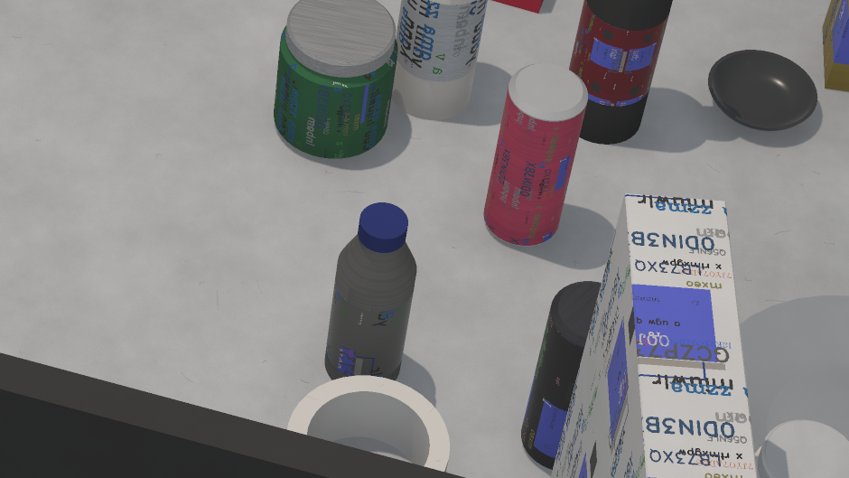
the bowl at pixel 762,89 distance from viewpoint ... 1.74 metres.
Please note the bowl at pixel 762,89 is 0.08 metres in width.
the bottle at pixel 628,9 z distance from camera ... 1.6 metres.
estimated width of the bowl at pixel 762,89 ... 0.08 metres.
